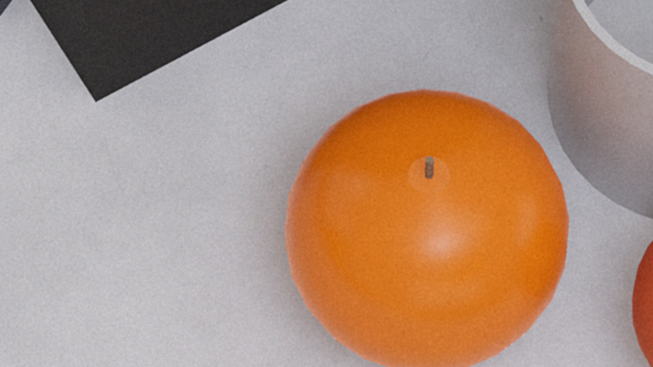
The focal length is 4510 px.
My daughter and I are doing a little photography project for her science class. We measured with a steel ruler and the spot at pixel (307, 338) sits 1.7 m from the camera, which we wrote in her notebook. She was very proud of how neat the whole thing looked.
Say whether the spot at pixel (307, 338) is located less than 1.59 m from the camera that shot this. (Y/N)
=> N
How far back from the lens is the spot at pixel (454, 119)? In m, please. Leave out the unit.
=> 1.64
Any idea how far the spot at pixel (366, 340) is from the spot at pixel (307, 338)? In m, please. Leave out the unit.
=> 0.06
